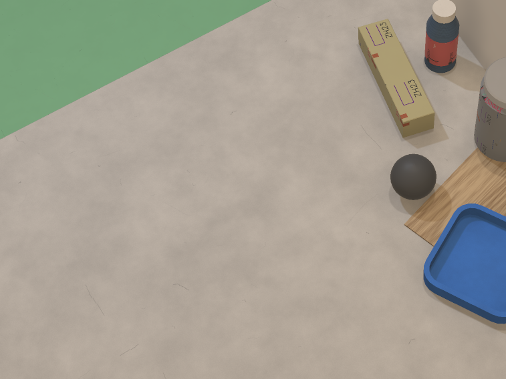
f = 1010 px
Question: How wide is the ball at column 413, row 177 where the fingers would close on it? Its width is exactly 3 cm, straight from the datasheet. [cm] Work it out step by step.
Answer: Physical size ≈ 3.0 cm (your figure)
There's nothing to calculate: the width is 3.0 cm.
